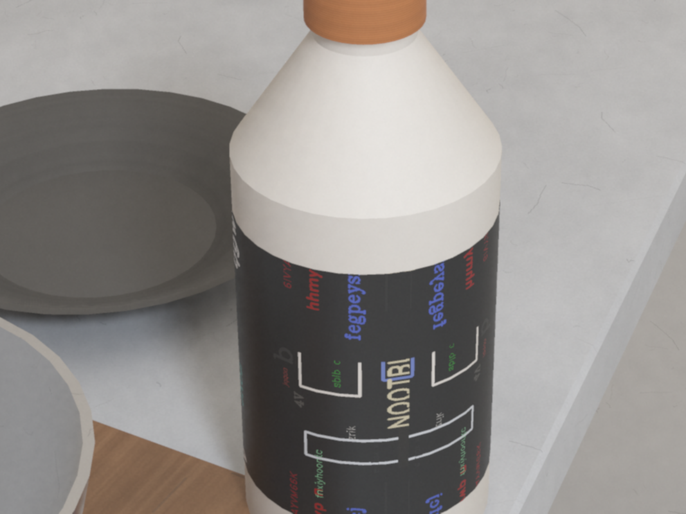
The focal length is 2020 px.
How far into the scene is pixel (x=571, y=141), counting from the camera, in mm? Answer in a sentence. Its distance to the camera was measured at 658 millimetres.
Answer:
The depth is 658 millimetres.
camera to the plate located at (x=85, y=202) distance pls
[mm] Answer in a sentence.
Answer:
The camera is 623 millimetres from the plate located at (x=85, y=202).
